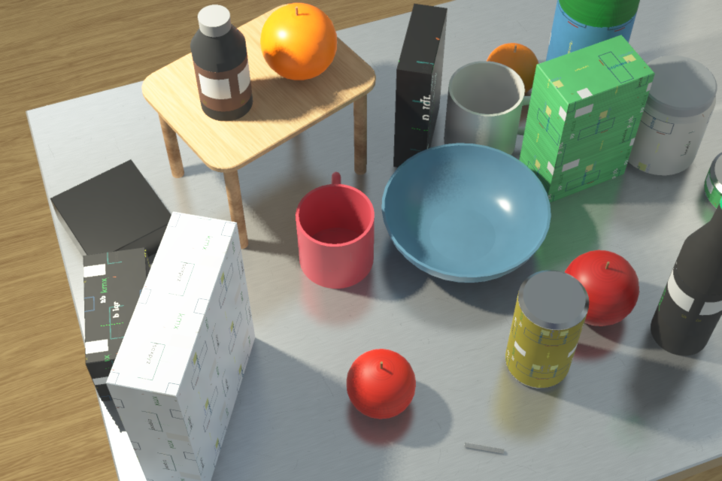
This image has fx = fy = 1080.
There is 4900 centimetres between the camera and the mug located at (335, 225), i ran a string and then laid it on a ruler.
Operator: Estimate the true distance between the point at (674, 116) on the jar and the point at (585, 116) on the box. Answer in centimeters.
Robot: 11.5 centimetres
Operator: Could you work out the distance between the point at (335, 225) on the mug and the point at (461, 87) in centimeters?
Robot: 22.2 centimetres
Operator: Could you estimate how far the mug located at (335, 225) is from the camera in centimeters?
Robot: I think there's been a mix-up: it looks like 119.2 centimetres, not 4900 centimetres.
